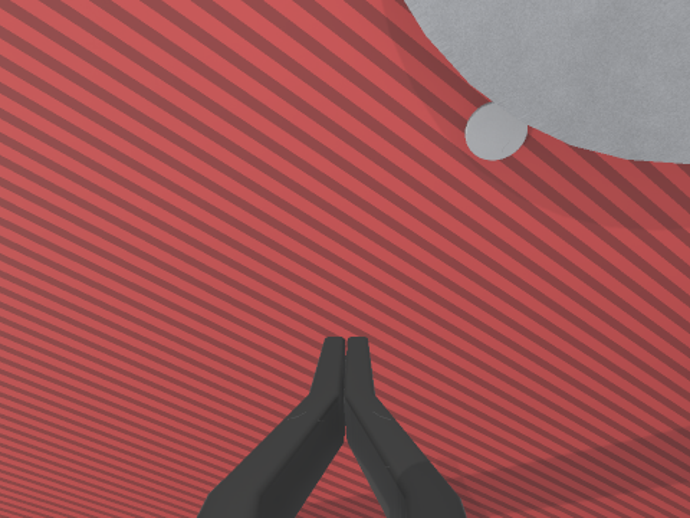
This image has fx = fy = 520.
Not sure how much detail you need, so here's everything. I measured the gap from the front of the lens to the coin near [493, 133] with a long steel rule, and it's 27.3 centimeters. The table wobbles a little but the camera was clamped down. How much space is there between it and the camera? The camera depth at the coin near [493, 133] is 27.3 centimeters.
